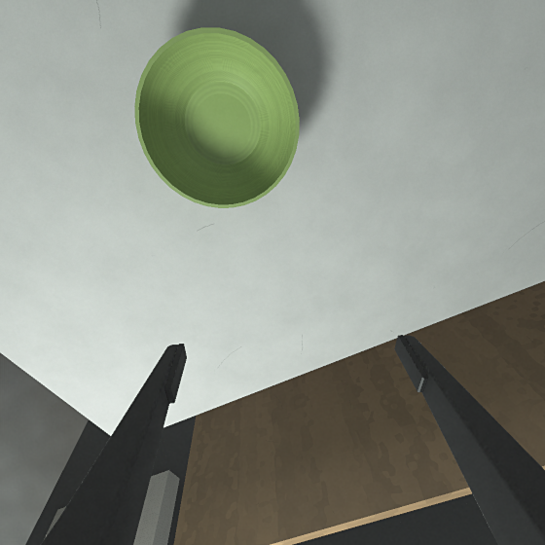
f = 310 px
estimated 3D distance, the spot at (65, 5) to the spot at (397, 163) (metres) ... 0.296
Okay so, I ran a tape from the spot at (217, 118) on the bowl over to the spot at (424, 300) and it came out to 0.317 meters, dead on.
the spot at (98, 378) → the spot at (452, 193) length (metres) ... 0.491
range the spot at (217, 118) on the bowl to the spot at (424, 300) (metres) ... 0.317
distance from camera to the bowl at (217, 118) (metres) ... 0.266
